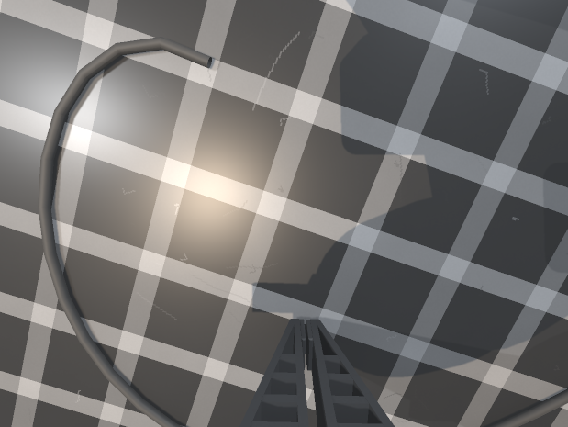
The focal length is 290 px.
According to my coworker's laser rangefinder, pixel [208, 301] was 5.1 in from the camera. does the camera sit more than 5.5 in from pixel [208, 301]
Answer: No.
